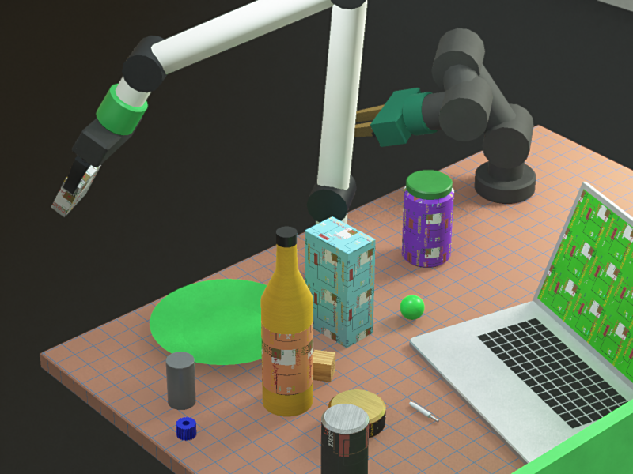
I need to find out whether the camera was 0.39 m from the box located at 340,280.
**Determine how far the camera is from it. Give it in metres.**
2.72 m.

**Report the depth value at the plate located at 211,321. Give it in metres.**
2.83 m.

